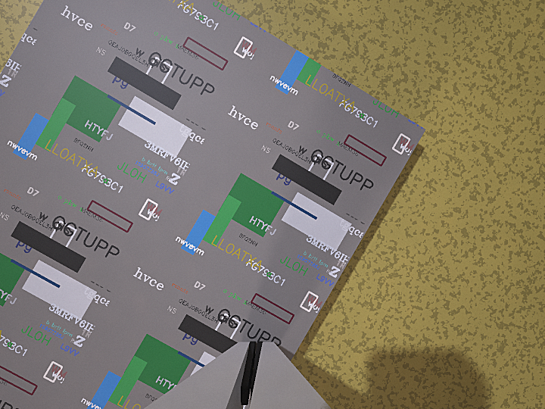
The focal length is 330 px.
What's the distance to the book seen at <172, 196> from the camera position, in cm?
14.1

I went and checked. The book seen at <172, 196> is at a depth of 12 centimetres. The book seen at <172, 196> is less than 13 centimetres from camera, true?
yes

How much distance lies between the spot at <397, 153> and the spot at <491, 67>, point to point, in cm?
5.8

